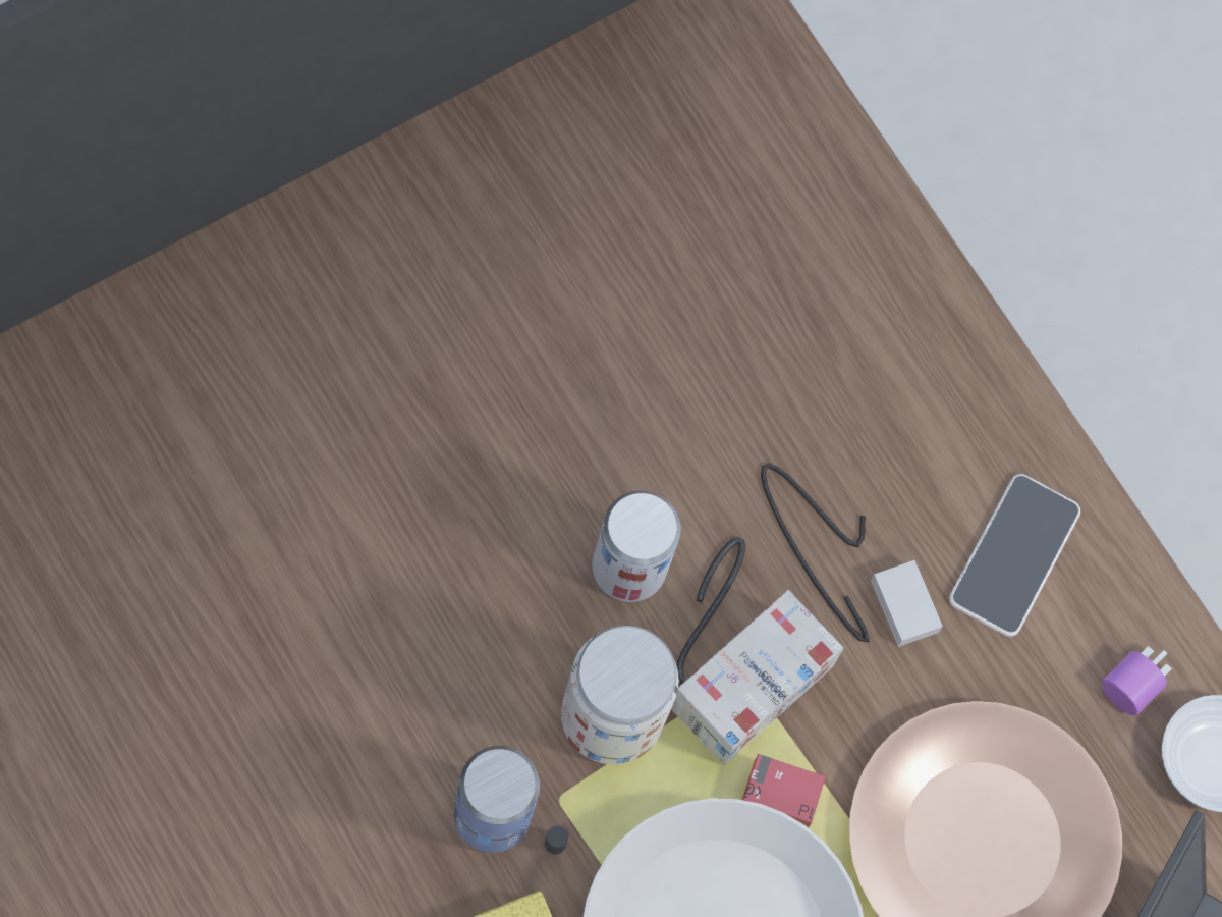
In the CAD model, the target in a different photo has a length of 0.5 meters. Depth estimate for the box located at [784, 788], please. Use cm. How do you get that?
Real span ≈ 6.1 cm
Edges: (749, 779), (816, 802)
Span in the image = √((816 - 749)² + (802 - 779)²) = 71 px
Focal length ≈ 3160 px
Depth = focal length × real span / span in the image = 3160 × 6.1 / 71 = 271.5 cm
